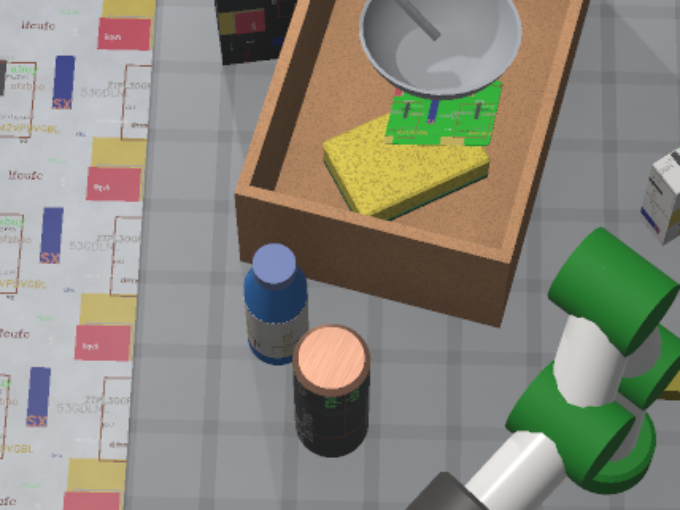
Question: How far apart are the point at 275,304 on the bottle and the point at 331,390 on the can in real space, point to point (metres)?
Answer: It's about 0.09 m.

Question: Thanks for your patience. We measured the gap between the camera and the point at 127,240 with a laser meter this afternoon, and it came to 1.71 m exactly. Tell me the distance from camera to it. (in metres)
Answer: The camera is 1.71 m from the point at 127,240.

